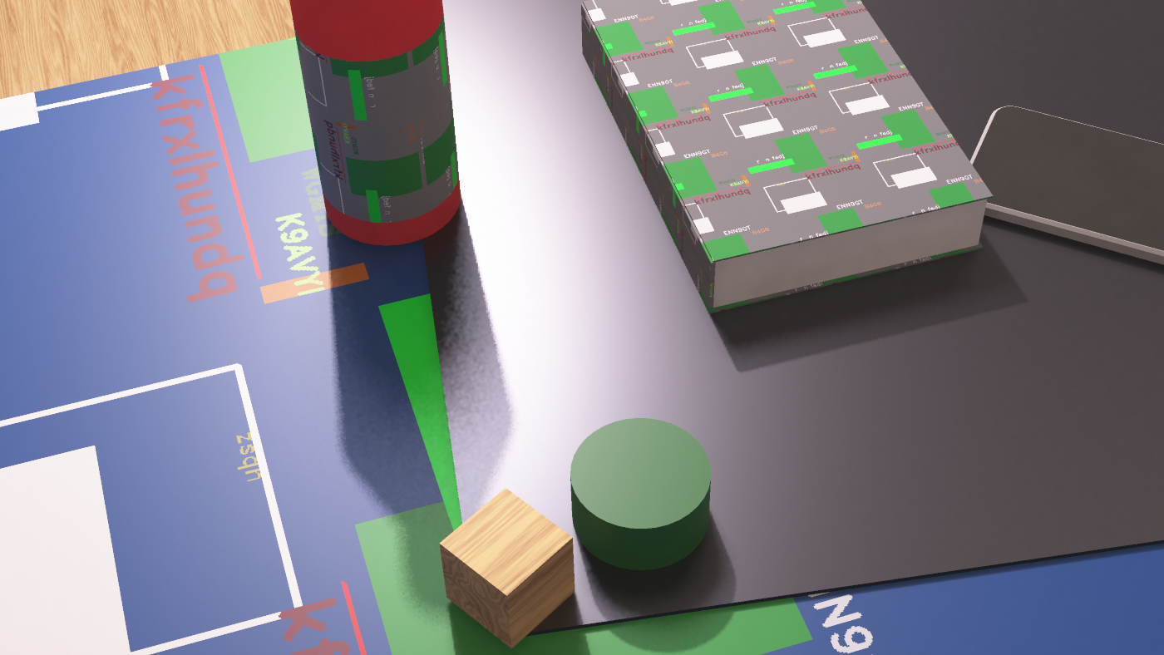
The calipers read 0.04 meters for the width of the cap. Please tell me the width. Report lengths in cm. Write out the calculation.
Physical span ≈ 4.0 cm (given)
There's nothing to calculate: the width is 4.0 cm.
